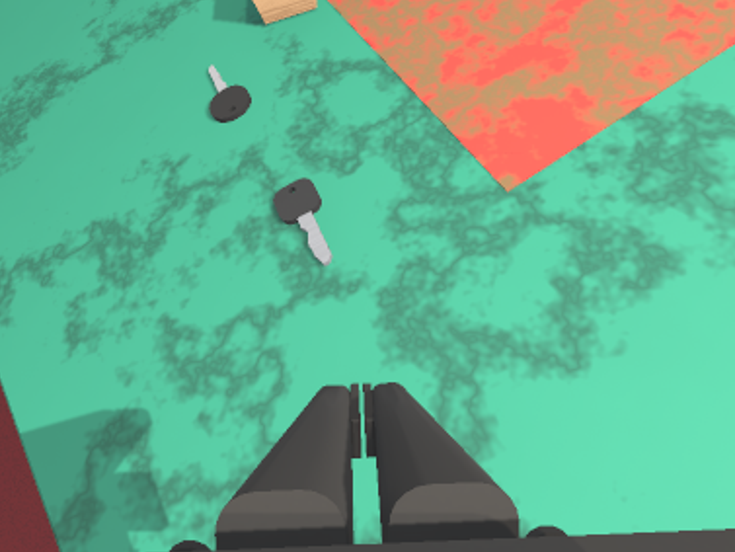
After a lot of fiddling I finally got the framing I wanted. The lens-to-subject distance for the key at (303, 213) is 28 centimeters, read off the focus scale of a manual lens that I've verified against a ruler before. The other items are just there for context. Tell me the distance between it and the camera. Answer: 28 centimeters.
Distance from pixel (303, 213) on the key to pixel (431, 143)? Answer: 6 centimeters.
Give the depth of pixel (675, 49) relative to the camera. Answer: 26.6 centimeters.
